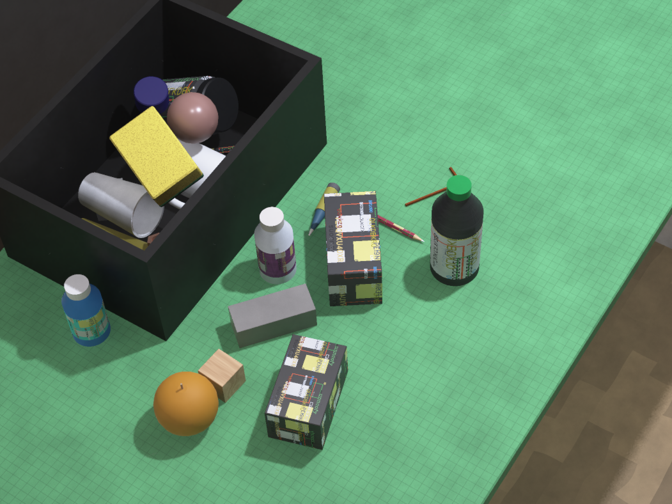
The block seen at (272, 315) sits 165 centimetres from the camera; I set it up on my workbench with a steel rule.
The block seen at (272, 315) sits 165 centimetres from the camera.
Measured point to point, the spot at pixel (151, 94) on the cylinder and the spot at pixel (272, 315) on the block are 34 centimetres apart.
